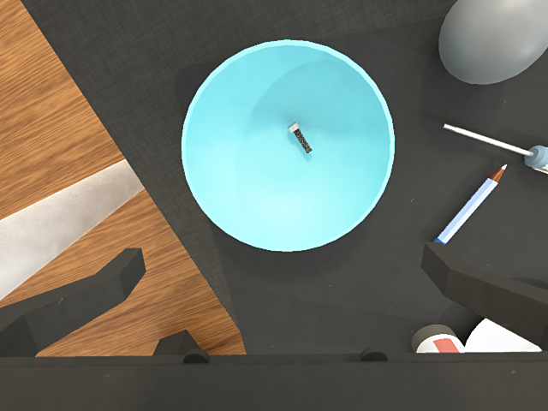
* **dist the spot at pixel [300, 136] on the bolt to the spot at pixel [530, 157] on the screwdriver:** 7.9 inches.
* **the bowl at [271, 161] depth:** 10.9 inches.
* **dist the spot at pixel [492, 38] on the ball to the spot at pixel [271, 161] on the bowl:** 6.9 inches.
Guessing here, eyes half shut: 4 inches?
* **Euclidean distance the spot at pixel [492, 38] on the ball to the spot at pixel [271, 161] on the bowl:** 6.9 inches.
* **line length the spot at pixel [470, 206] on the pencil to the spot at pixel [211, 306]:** 51.1 inches.
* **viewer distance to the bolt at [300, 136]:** 10.2 inches.
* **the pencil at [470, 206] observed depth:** 11.2 inches.
